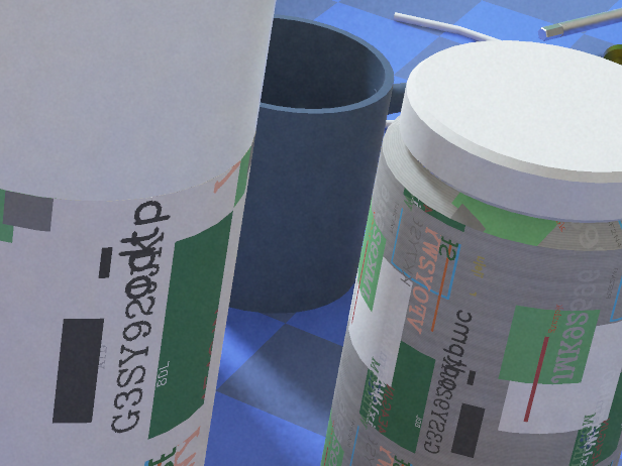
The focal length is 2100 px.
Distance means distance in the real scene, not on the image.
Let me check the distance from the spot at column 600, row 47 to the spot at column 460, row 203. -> 40.6 centimeters.
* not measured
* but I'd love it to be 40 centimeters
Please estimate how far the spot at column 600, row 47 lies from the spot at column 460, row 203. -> 40.6 centimeters.
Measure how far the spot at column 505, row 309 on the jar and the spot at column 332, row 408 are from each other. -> 8.5 centimeters.
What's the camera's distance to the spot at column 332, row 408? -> 61.1 centimeters.
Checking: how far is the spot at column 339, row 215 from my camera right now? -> 69.6 centimeters.
